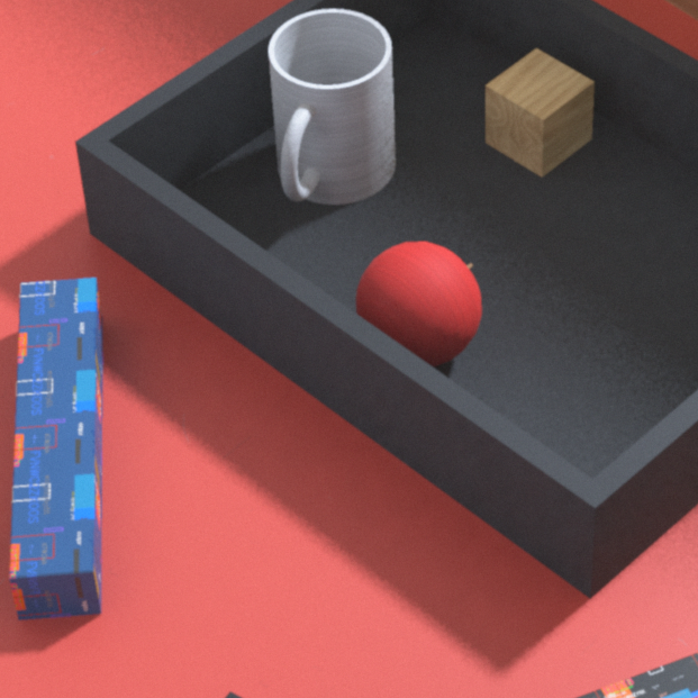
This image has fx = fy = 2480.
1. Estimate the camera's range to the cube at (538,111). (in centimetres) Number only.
148
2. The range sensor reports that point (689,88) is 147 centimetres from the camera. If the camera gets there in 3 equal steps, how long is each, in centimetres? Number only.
49
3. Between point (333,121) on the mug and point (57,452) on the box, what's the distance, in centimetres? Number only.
27
